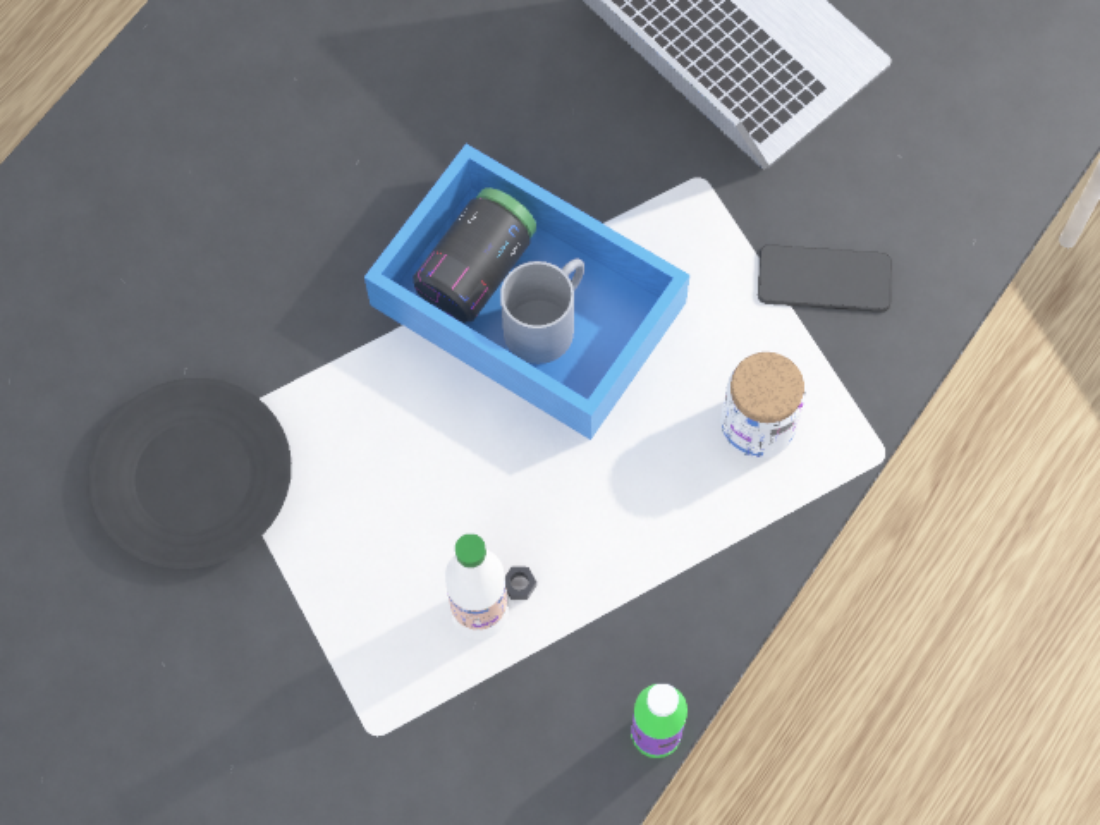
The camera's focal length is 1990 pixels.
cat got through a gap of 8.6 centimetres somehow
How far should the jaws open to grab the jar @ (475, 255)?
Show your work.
Depth: about 221.6 cm
Endpoints: (446, 232), (505, 276)
Size in the image = sqrt((505 - 446)^2 + (276 - 232)^2) = 74 px
Actual size = depth * size in the image / focal length = 221.6 * 74 / 1990 = 8.2 cm
